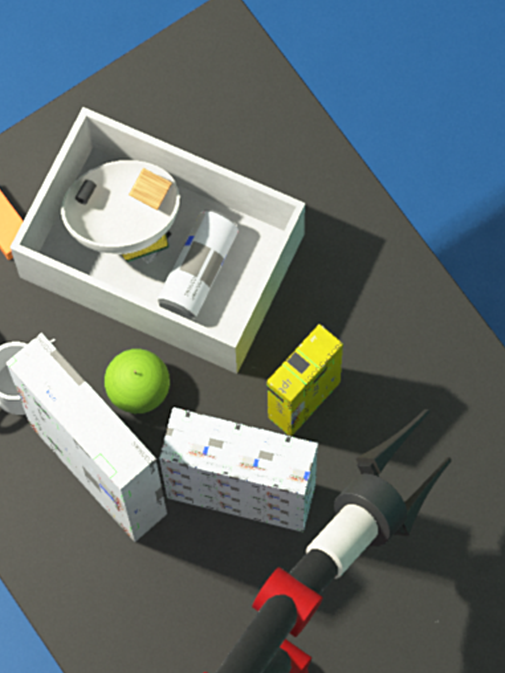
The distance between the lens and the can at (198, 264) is 3.15 metres.
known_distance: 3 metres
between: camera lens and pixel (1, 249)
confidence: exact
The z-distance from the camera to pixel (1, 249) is 3 metres.
